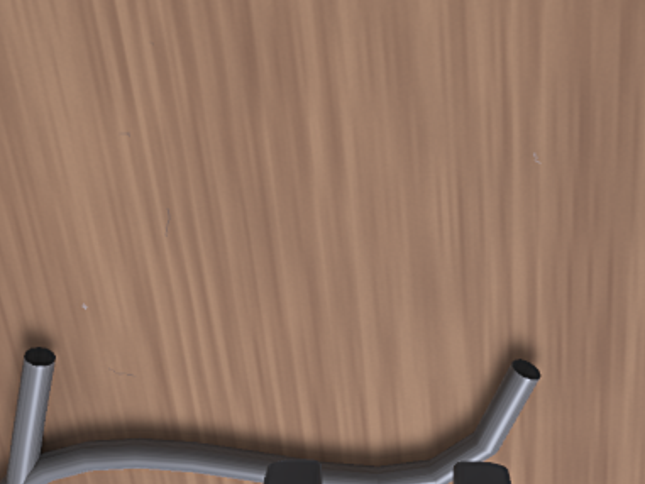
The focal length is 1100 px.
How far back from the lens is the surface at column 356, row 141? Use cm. 21.7
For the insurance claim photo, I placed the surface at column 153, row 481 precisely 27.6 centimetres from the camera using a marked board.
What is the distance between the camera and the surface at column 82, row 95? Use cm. 22.6
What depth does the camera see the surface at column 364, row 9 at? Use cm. 21.1
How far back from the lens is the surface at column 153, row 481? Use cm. 27.6
